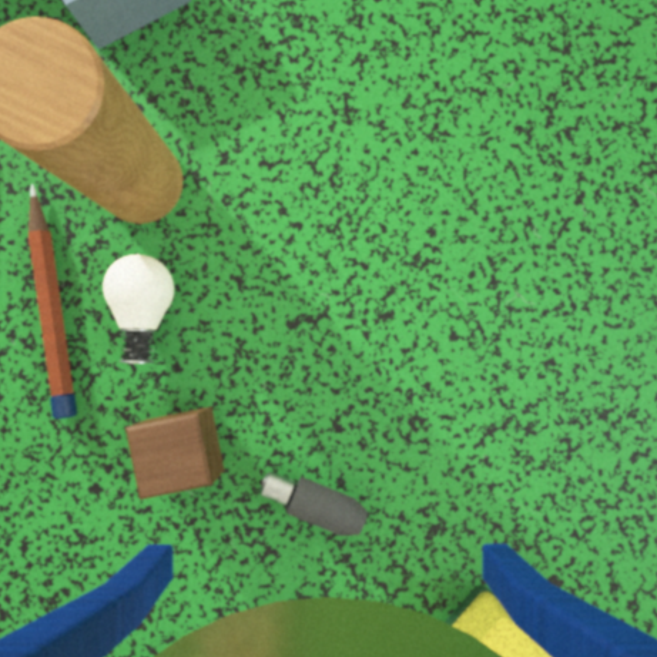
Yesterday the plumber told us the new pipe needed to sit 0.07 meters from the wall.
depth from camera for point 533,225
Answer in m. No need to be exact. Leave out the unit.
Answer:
0.23
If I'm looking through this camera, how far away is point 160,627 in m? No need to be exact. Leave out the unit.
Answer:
0.22
